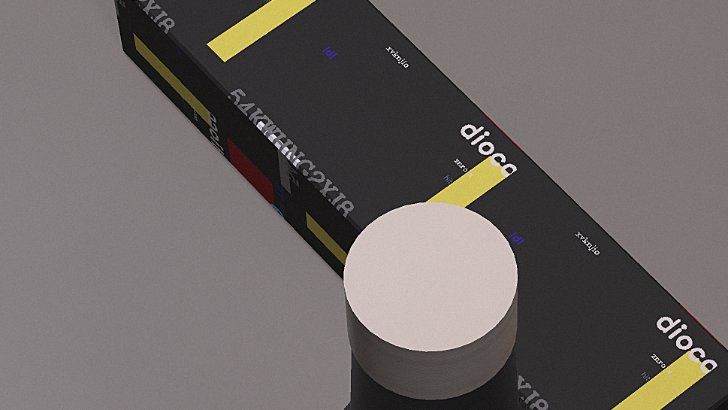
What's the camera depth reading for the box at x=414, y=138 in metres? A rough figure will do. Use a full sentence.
In camera coordinates, the box at x=414, y=138 has a depth of 0.78 meters.
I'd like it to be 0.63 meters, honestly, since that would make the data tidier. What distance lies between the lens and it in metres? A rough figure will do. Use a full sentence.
In camera coordinates, the box at x=414, y=138 has a depth of 0.78 meters.
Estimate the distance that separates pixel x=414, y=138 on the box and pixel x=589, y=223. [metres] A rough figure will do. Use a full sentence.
The 3D distance between pixel x=414, y=138 on the box and pixel x=589, y=223 comes to 0.05 meters.
